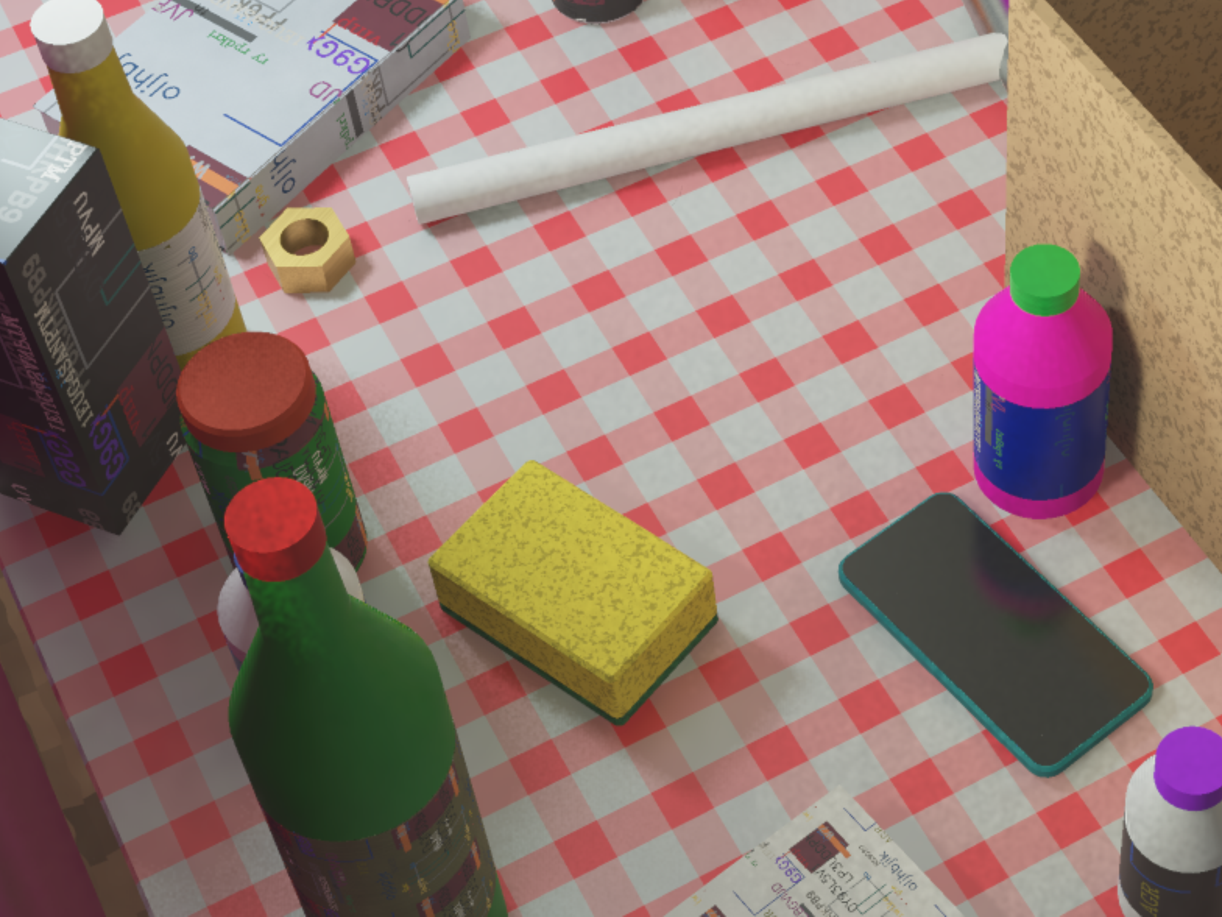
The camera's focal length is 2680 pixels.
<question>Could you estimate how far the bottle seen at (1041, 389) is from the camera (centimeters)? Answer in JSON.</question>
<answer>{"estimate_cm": 116.4}</answer>
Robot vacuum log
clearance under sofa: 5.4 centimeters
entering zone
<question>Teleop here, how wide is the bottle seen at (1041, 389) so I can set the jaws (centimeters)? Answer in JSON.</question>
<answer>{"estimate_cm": 6}</answer>
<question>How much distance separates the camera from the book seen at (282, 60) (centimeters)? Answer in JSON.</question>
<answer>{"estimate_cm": 138.5}</answer>
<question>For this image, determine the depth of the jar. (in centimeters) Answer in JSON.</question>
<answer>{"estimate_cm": 111.5}</answer>
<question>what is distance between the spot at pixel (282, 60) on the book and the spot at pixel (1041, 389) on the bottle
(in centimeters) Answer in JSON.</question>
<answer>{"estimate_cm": 47.1}</answer>
